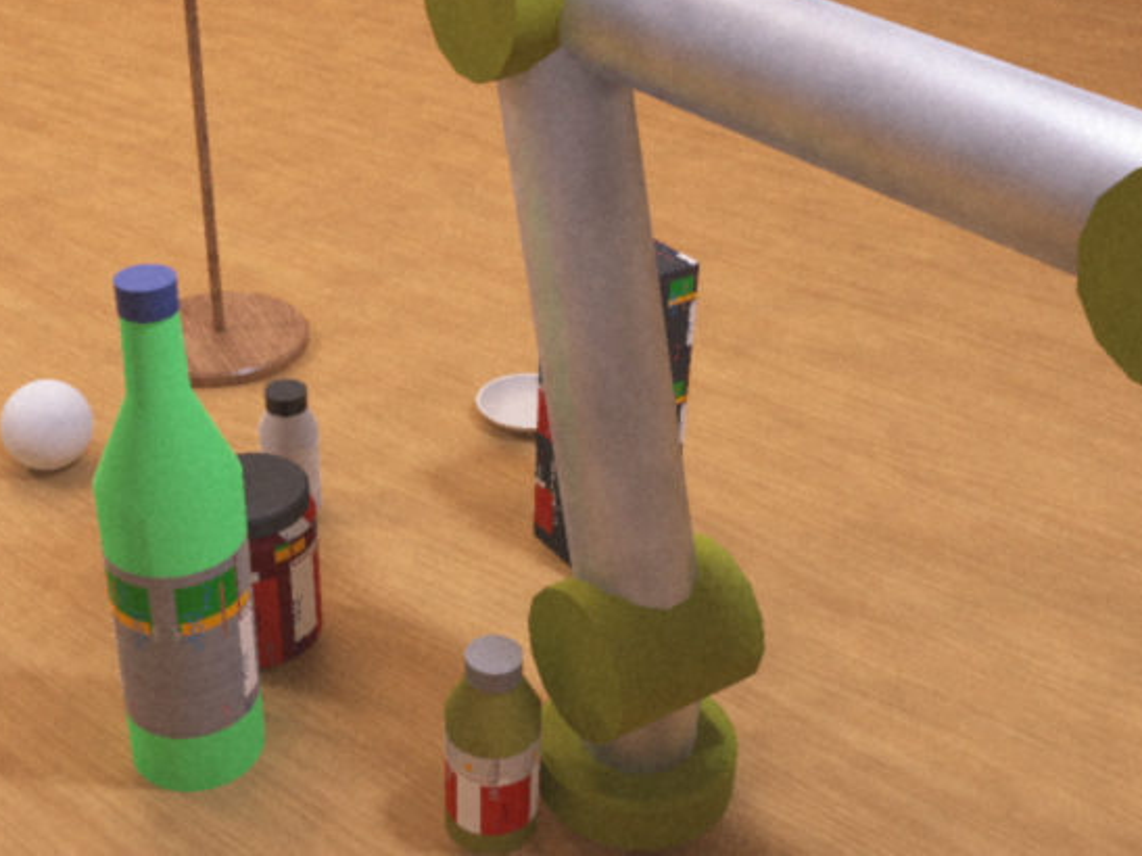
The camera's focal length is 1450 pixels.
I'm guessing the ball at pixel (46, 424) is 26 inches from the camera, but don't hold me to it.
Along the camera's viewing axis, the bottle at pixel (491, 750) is 29 inches out.
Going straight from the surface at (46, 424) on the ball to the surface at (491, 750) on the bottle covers 19 inches.
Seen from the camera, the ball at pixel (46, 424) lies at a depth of 41 inches.
